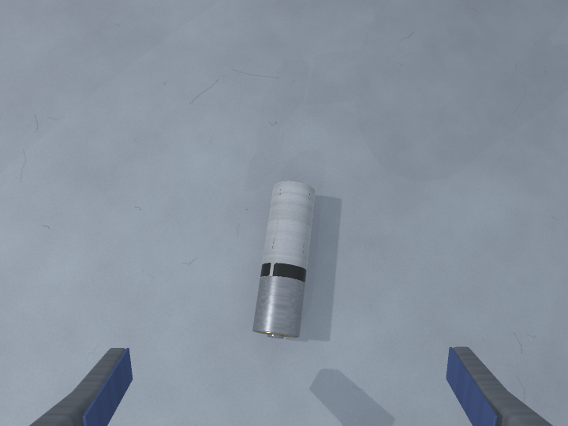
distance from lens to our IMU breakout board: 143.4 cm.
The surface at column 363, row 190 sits 22.5 cm from the camera.
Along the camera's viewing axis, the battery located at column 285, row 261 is 18.7 cm out.
